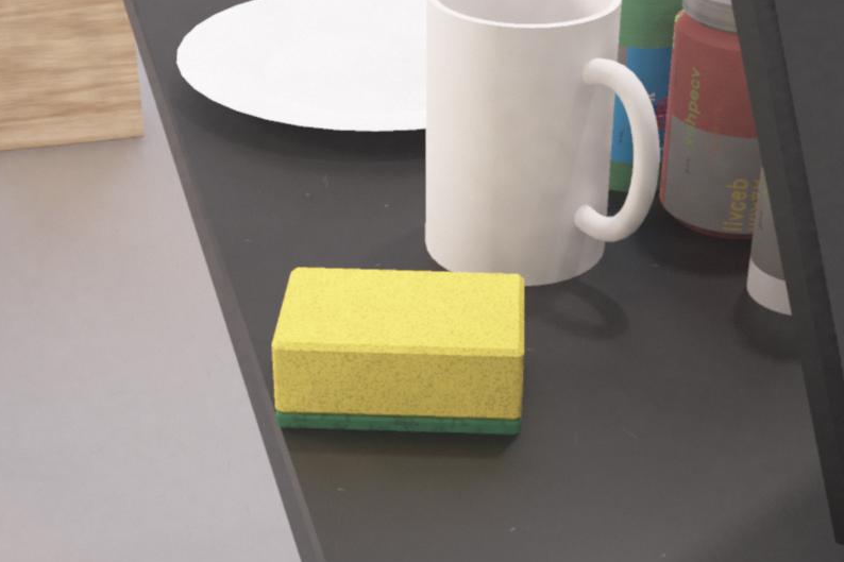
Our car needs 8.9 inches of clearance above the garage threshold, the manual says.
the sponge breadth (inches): 3.5
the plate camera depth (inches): 34
